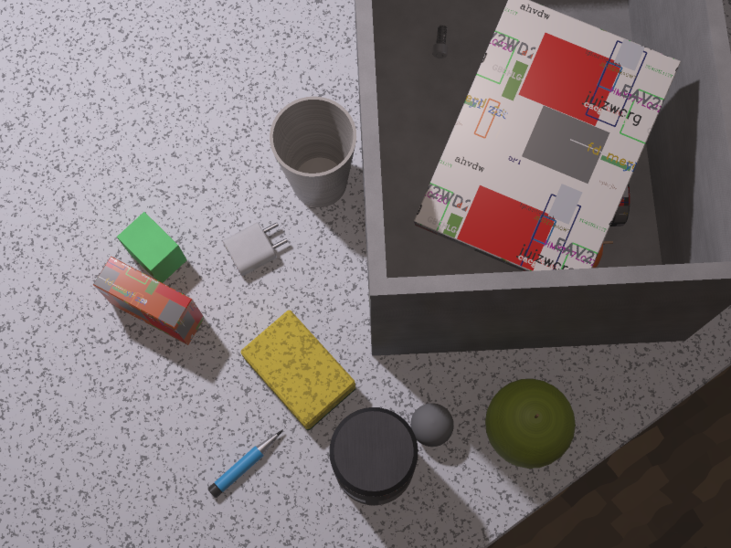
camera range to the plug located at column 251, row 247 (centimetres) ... 101.8
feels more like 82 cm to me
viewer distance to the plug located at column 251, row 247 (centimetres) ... 101.8
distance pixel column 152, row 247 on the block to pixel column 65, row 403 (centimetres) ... 16.9
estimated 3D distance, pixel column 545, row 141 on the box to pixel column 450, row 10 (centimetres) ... 29
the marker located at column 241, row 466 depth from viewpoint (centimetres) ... 96.7
